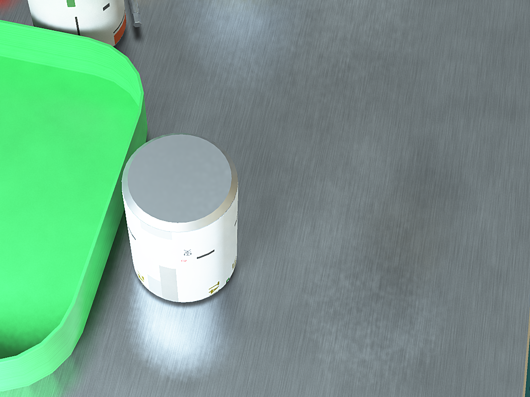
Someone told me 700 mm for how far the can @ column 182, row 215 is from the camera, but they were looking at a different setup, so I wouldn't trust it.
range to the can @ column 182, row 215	701 mm
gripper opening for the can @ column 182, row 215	72 mm
